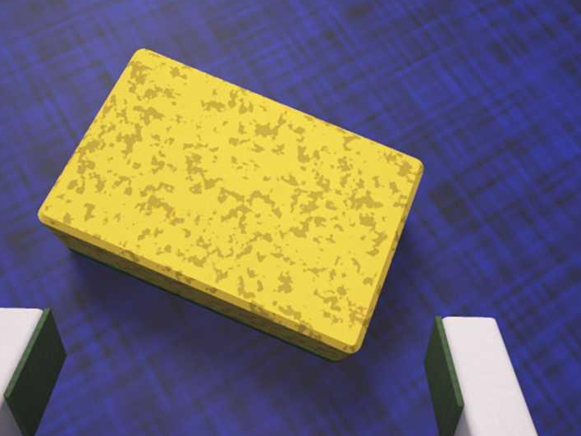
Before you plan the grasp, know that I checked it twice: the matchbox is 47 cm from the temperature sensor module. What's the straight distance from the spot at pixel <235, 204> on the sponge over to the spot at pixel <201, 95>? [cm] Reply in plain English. The direct distance between the spot at pixel <235, 204> on the sponge and the spot at pixel <201, 95> works out to 4 centimetres.
